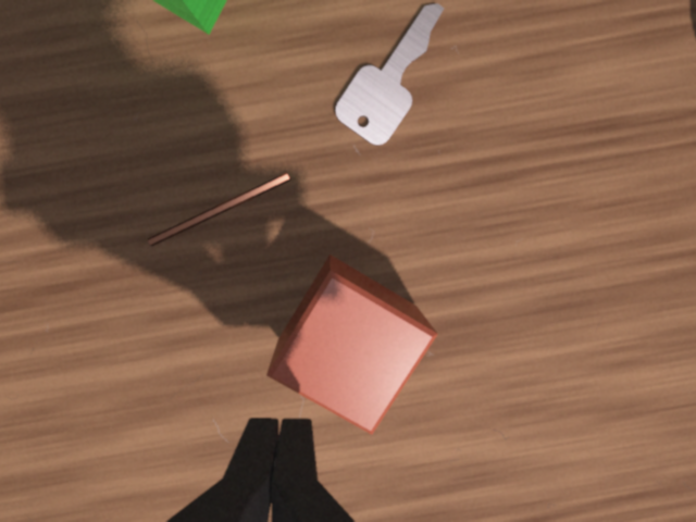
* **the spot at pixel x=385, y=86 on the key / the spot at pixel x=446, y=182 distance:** 3.9 cm.
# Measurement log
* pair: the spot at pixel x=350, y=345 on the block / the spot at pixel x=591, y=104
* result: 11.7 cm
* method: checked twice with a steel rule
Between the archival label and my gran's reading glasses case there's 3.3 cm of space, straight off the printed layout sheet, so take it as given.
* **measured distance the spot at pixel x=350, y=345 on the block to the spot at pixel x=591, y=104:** 11.7 cm.
